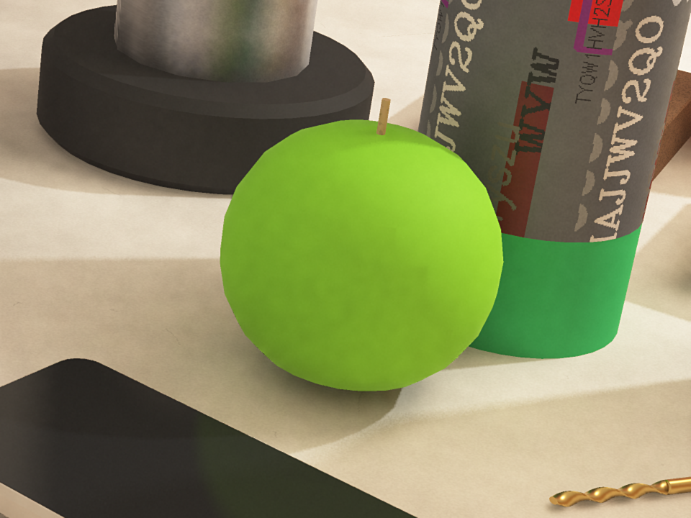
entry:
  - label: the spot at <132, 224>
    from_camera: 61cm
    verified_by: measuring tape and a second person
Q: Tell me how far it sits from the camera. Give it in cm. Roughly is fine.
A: It's 61cm away.
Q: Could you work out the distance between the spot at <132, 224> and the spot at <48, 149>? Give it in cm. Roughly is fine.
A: I get 7cm.
